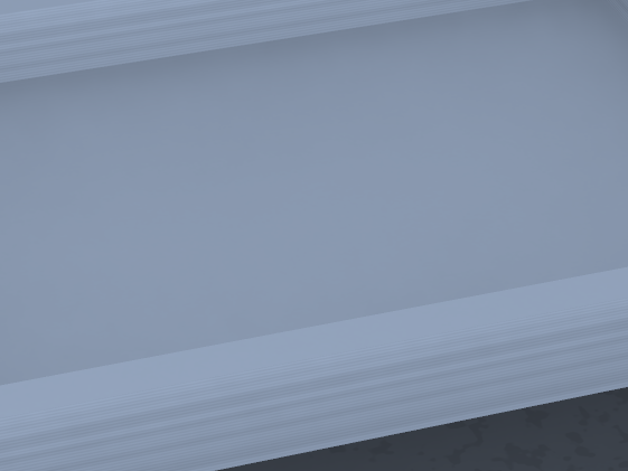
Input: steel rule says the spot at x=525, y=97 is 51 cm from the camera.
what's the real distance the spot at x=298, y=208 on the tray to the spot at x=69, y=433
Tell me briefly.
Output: Straight line: 9 cm.
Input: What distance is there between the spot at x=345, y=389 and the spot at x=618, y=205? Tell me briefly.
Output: I get 8.8 cm.
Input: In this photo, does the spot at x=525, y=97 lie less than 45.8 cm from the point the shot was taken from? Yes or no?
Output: no
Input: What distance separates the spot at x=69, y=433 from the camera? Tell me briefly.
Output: Depth: 40.1 cm.
